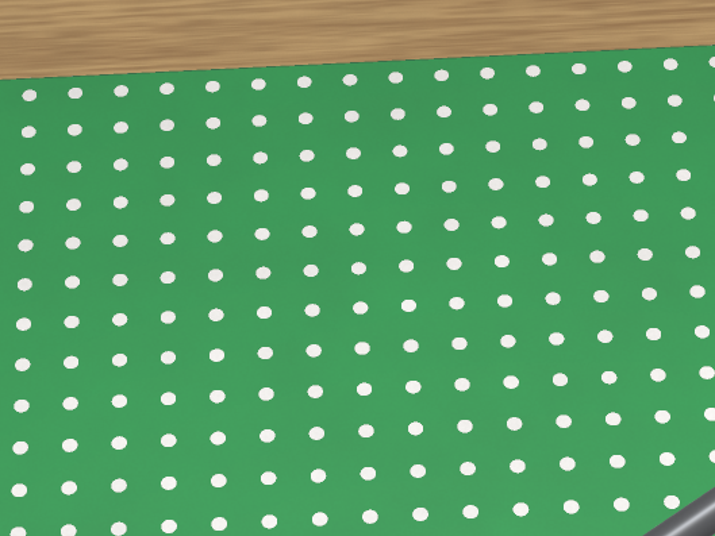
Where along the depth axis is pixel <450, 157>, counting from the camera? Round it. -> 86 cm.
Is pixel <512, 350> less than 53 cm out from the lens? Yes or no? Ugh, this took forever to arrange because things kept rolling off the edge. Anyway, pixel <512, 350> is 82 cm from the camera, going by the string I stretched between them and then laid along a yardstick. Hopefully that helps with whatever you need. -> No.
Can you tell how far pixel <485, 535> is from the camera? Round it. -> 79 cm.
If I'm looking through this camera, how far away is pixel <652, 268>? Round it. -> 83 cm.
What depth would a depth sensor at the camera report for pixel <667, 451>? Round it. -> 80 cm.
